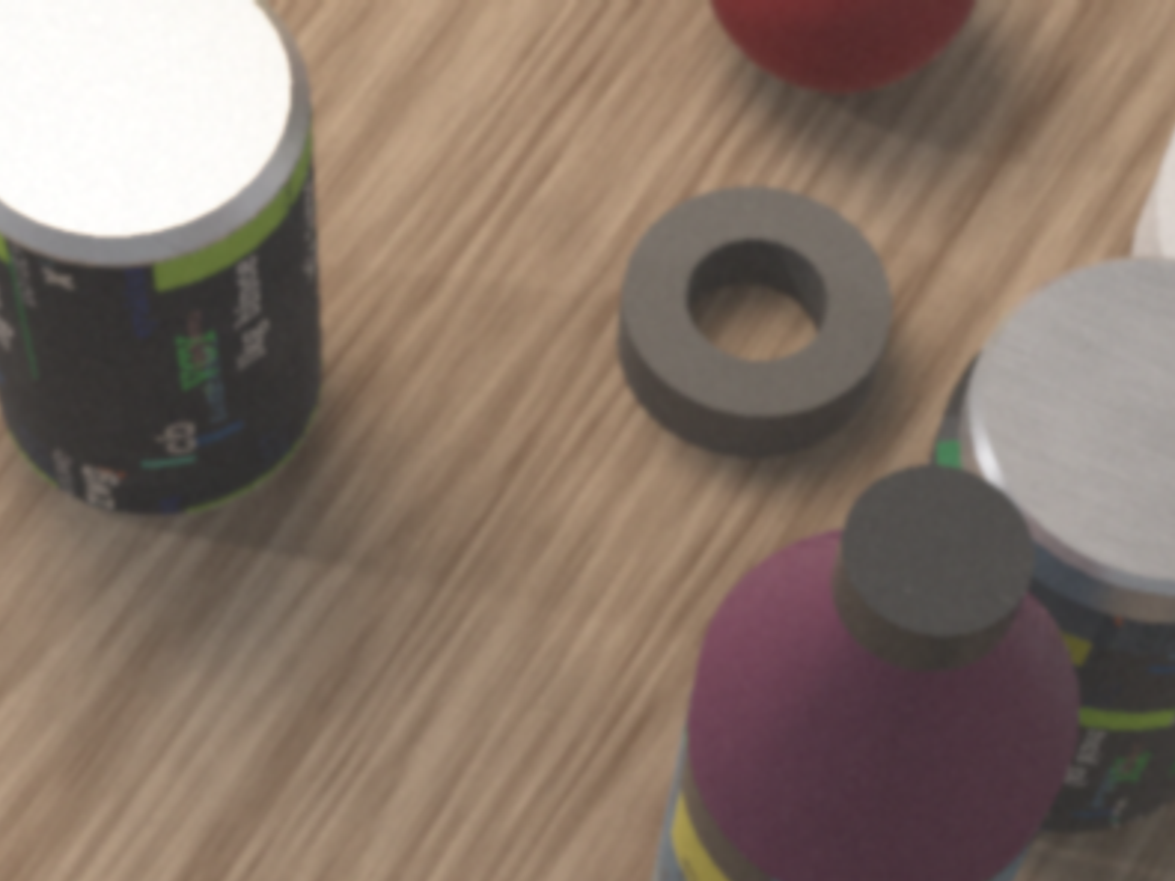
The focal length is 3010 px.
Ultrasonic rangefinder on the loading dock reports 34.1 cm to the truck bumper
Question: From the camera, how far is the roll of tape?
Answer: It's about 68.3 cm away.

